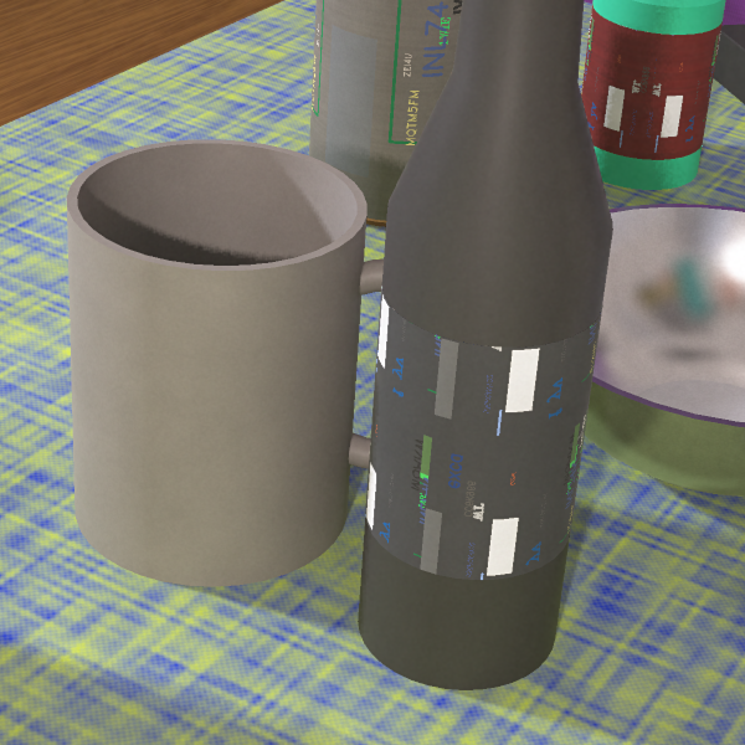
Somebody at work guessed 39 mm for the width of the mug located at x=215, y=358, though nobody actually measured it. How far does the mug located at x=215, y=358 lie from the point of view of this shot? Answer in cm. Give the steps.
True size ~ 8.5 cm
Edge pixels: (71, 366), (356, 359)
Size in pixels = sqrt((356 - 71)**2 + (366 - 359)**2) = 285 px
Focal length ~ 1860 px
Distance from the camera = focal length * true size / size in pixels = 1860 * 8.5 / 285 = 55.5 cm
